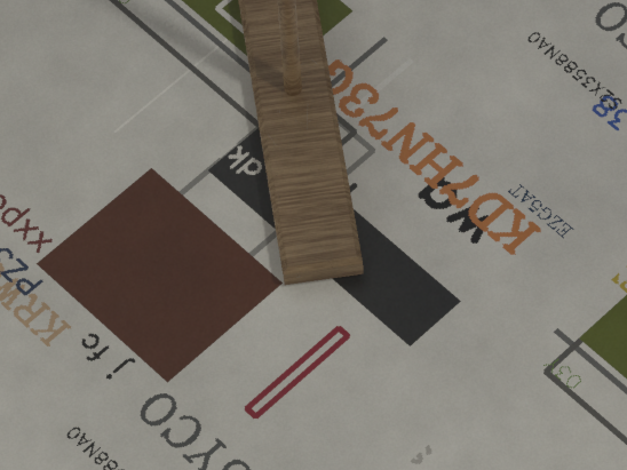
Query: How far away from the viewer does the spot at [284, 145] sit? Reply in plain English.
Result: I'd say 4.7 feet.
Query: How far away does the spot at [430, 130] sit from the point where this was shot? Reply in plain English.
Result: Somewhere near 4.8 feet.
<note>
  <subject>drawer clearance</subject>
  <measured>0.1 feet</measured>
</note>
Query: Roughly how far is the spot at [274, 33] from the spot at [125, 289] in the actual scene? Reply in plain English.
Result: ~0.4 feet
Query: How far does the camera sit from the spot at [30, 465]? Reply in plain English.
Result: Estimated at 4.5 feet.
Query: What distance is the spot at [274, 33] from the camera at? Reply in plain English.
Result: 4.8 feet or so.
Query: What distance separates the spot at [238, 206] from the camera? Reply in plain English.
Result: Around 4.7 feet.
